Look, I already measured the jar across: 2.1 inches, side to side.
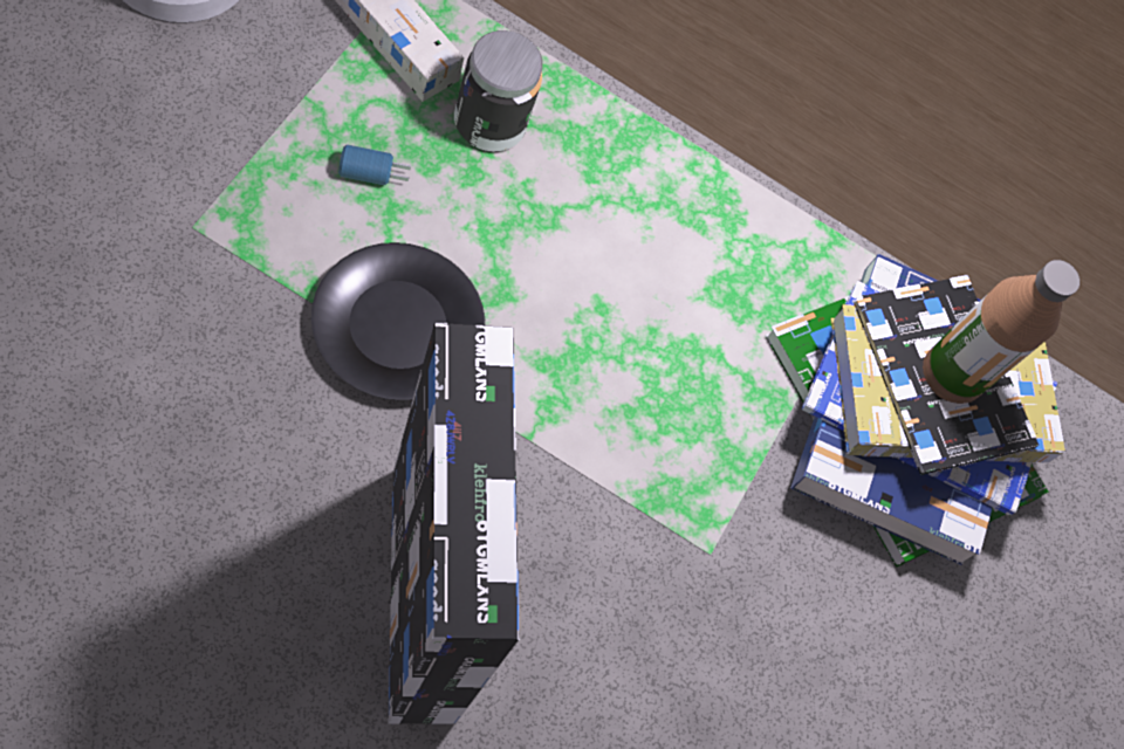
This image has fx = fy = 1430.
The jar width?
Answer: The span of the jar from edge to edge is 2.1 inches.
